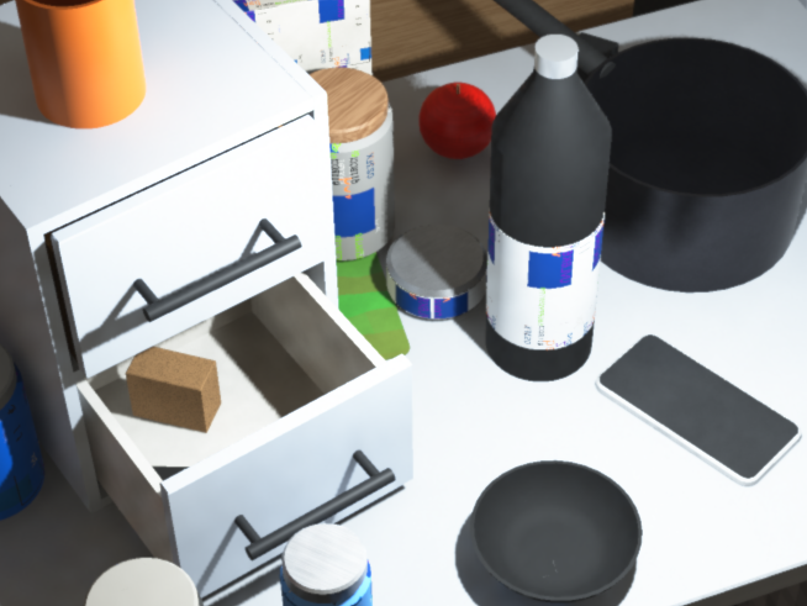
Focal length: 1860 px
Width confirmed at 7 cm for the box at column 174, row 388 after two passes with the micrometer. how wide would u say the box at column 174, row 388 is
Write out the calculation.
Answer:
Physical size = 7.0 cm (from the question)
So the width is 7.0 cm.
